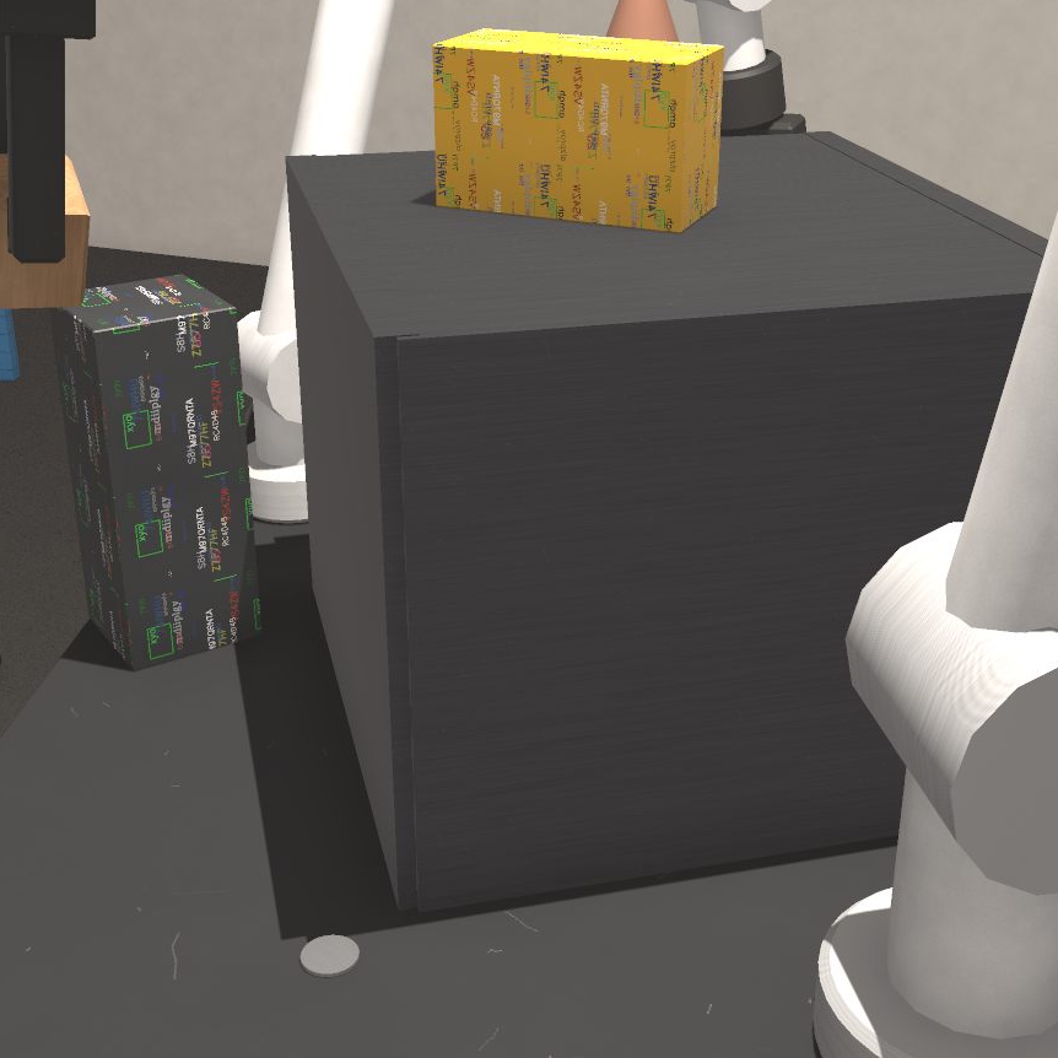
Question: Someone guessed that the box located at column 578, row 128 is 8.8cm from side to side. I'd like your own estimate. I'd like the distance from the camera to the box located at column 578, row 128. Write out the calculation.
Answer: Actual size ≈ 8.3 cm
Edges: (567, 220), (580, 36)
Apparent size = √((580 − 567)² + (220 − 36)²) = 184 px
Focal length ≈ 1620 px
Depth = focal length × actual size / apparent size = 1620 × 8.3 / 184 = 73.1 cm
